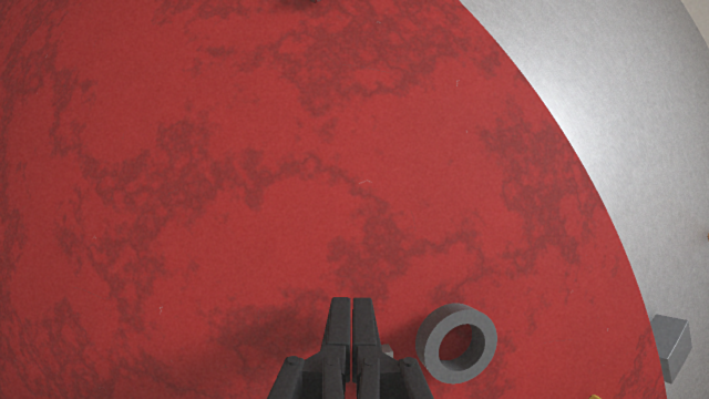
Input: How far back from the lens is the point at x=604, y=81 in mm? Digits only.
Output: 1329
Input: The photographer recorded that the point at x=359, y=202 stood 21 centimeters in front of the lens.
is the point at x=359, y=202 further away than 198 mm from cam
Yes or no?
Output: yes
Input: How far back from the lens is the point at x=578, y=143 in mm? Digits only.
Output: 1369
